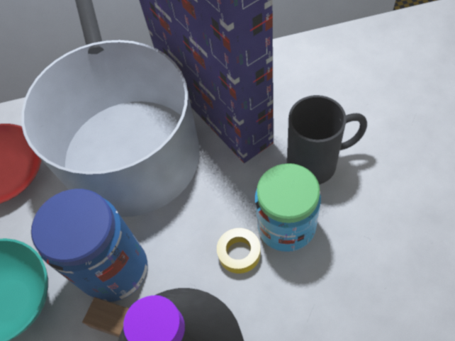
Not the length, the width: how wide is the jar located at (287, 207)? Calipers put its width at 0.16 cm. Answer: It looks closer to 7.2 cm, so I'd double-check that 0.16 cm.
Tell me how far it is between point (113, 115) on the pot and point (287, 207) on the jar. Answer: 33.7 cm.
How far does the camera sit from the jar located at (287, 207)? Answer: 51.3 cm.
